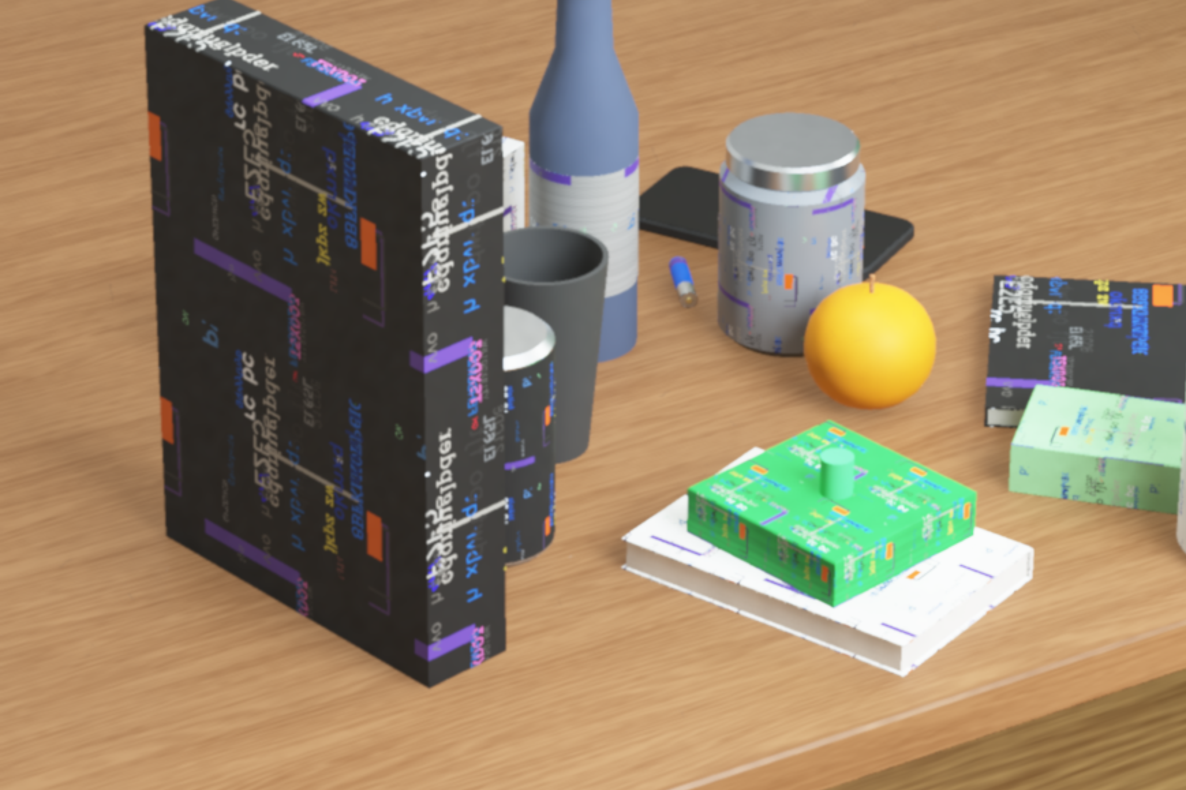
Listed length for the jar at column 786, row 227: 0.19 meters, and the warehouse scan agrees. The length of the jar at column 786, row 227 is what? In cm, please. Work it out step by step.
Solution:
Real span ≈ 19.0 cm (your figure)
No estimate is needed, so the answer is 19.0 cm.
